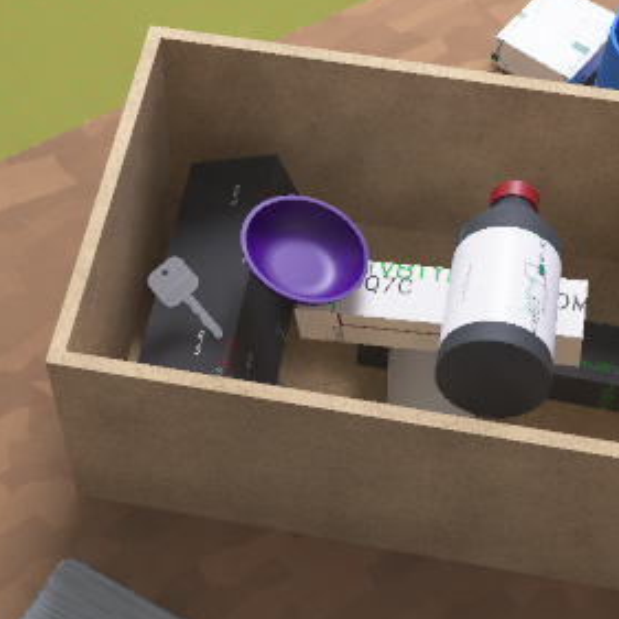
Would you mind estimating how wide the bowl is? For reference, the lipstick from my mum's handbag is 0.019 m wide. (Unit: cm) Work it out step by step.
Depth ≈ 91.2 cm
Endpoints: (245, 221), (361, 279)
Size in pixels = √((361 − 245)² + (279 − 221)²) = 130 px
Focal length ≈ 1450 px
Physical size = depth × size in pixels / focal length = 91.2 × 130 / 1450 = 8.2 cm
